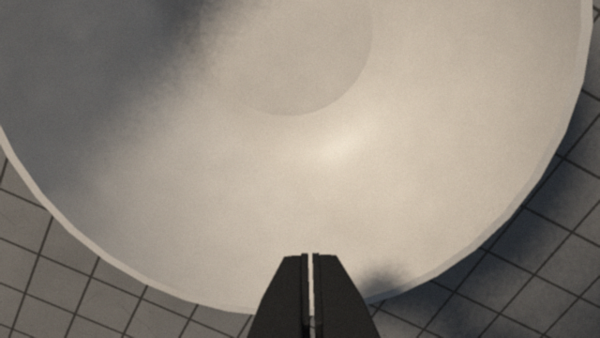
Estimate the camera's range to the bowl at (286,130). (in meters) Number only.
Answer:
0.221
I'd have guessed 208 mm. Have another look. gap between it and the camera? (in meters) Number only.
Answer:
0.221
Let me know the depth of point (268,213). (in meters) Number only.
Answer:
0.211
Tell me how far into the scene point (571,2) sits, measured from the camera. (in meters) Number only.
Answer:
0.136
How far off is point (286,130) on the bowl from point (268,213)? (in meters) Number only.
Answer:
0.037
